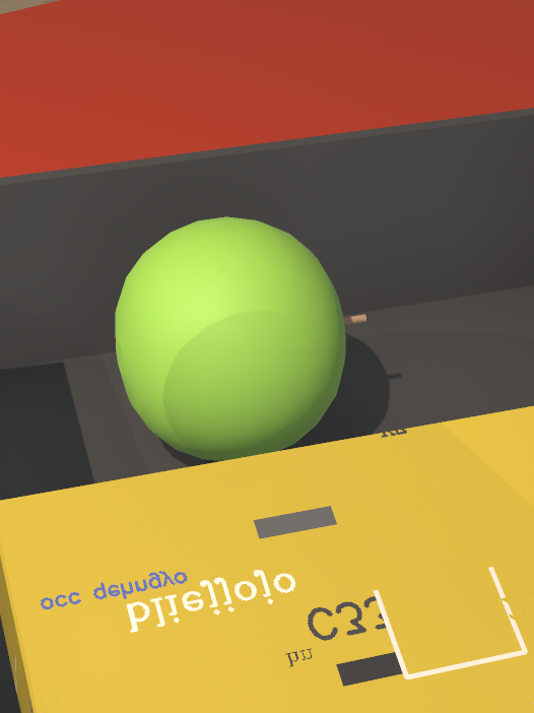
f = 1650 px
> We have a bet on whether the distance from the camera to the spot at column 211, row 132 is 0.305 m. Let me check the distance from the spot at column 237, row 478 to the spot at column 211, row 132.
approximately 0.34 m
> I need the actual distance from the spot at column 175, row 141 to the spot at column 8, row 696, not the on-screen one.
approximately 0.339 m
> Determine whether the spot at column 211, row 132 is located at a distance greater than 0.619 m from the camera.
yes
